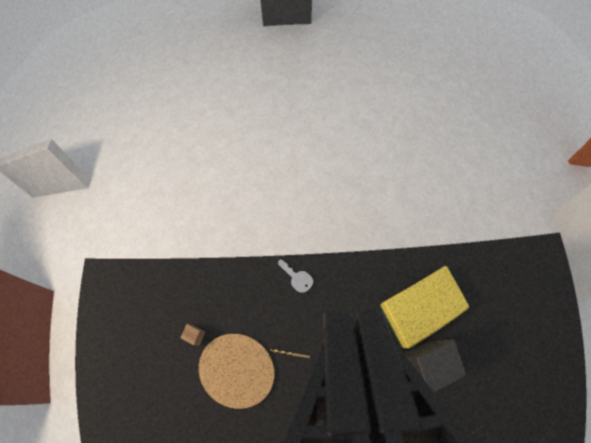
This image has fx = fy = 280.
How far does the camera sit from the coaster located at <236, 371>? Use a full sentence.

The camera is separated from the coaster located at <236, 371> by 30.9 cm.

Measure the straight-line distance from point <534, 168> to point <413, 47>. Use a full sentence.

Point <534, 168> and point <413, 47> are 119.9 cm apart.

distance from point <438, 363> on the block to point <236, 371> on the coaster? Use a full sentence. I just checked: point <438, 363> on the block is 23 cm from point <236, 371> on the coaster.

As the crow flies, point <438, 363> on the block to point <236, 371> on the coaster is 23 cm.

